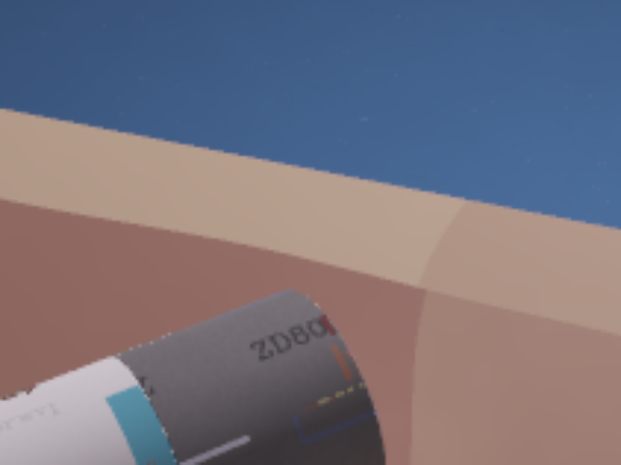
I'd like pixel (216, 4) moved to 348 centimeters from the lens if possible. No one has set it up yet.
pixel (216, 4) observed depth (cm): 197
